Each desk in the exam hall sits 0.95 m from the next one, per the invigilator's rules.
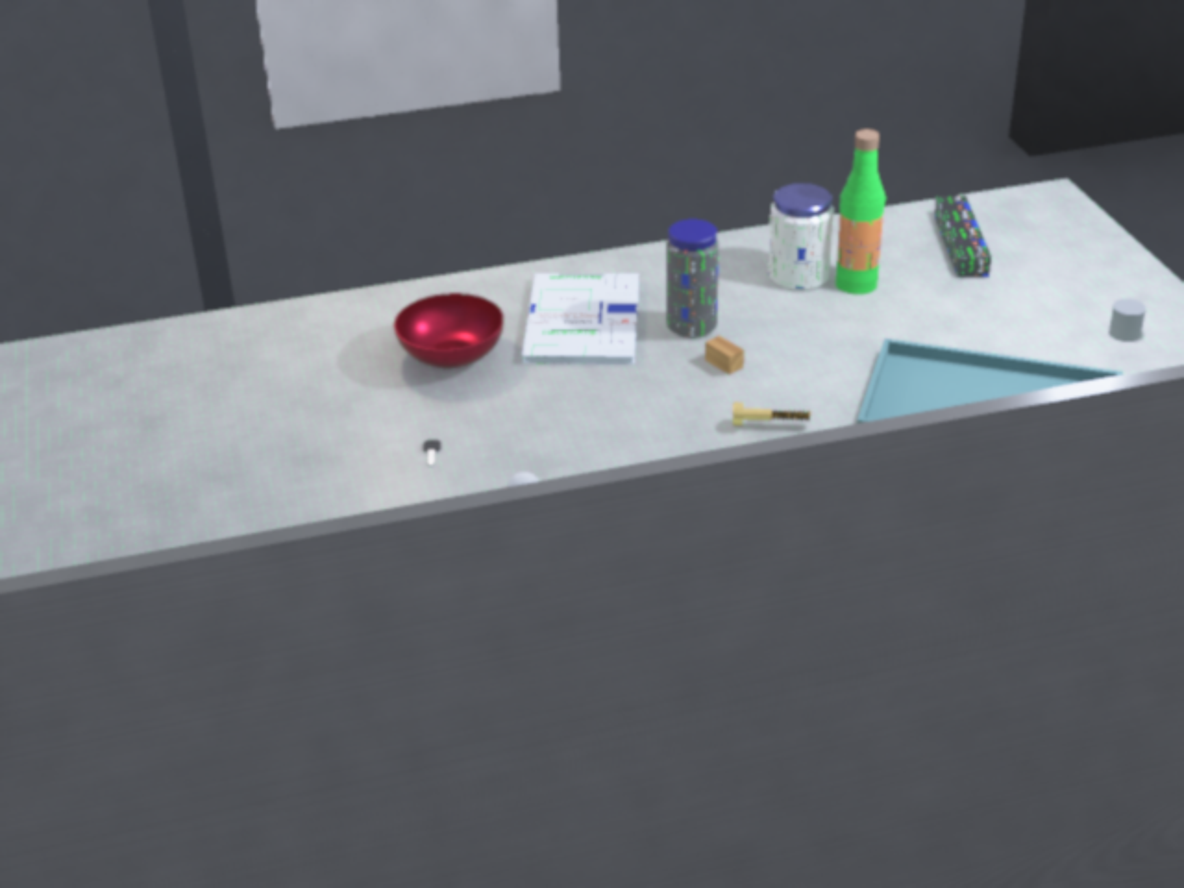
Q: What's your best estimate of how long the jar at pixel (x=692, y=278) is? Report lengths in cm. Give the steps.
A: Distance from the camera ≈ 228.5 cm
Edges: (692, 221), (692, 337)
Size in the image = 337 - 221 = 116 px
Focal length ≈ 1710 px
True size = distance from the camera · size in the image / focal length = 228.5 · 116 / 1710 = 15.5 cm
